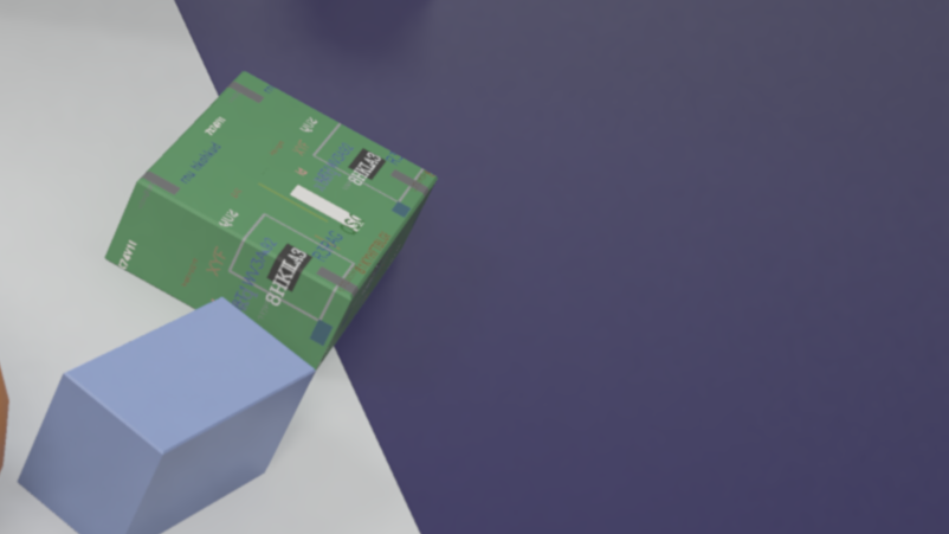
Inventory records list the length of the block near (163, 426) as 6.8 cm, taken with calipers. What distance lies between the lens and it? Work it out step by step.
Real size ≈ 6.8 cm (your figure)
Edge pixels: (36, 498), (289, 349)
Apparent size = √((289 − 36)² + (498 − 349)²) = 294 px
Focal length ≈ 2500 px
Distance = focal length × real size / apparent size = 2500 × 6.8 / 294 = 57.8 cm
